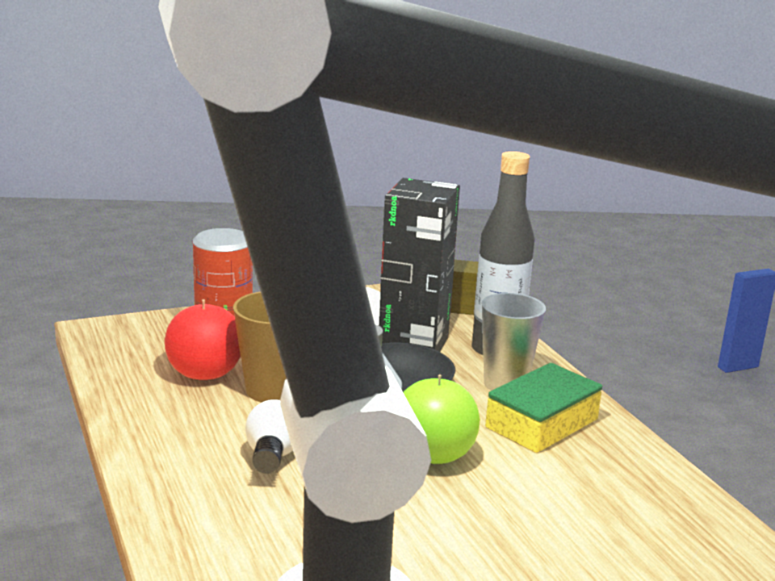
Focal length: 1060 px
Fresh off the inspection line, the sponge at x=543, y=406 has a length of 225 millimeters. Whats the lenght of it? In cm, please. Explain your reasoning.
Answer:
Physical size = 22.5 cm, as given
Answer: 22.5 cm
